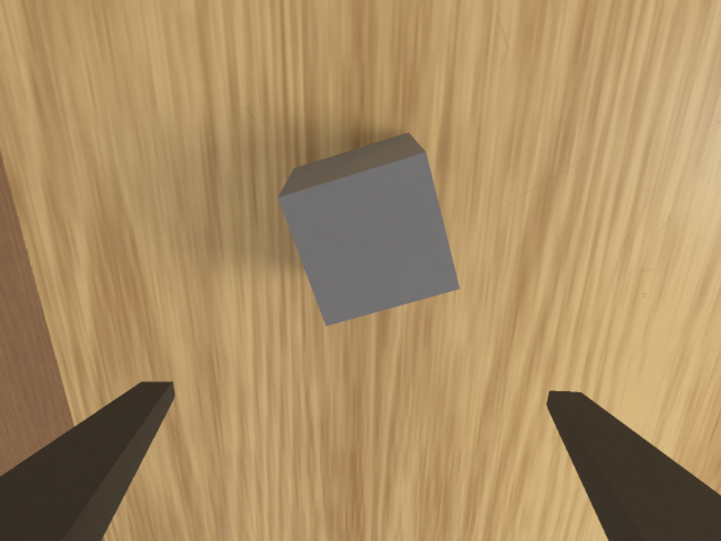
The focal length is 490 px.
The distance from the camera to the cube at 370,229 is 6.9 inches.
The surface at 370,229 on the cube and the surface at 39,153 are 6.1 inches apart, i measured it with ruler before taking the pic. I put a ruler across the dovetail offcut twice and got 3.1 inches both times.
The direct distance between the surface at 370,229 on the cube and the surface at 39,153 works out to 6.1 inches.
